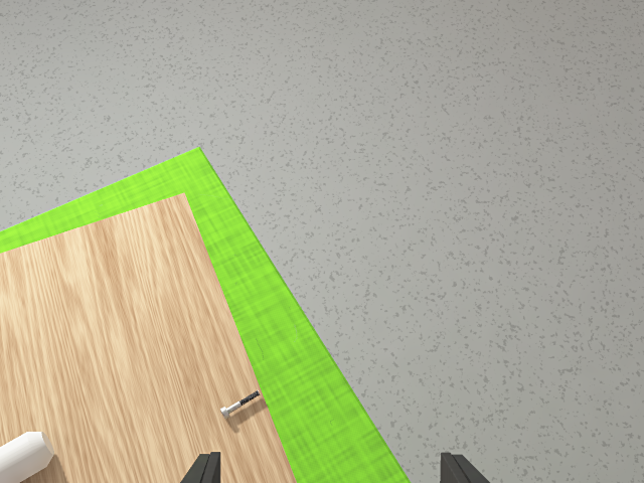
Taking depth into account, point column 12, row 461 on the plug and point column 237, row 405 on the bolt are 137 mm apart.
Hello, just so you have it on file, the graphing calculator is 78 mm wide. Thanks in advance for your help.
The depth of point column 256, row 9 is 1795 mm.
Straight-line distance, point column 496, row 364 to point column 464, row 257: 243 mm.
